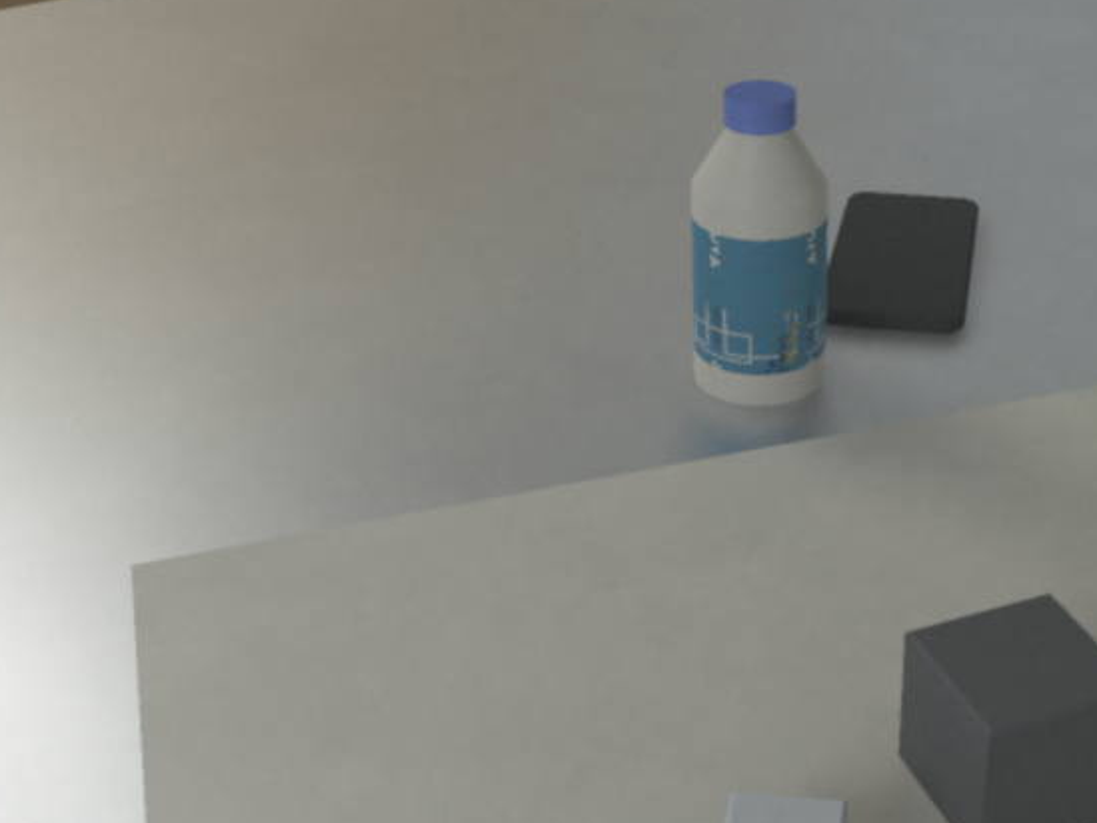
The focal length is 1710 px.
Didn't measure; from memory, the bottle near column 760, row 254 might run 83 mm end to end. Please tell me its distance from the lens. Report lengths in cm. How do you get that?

Physical span ≈ 13.8 cm
Edge pixels: (760, 80), (760, 404)
Span in the image = 404 - 80 = 324 px
Distance from the camera = focal length × physical span / span in the image = 1710 × 13.8 / 324 = 72.8 cm
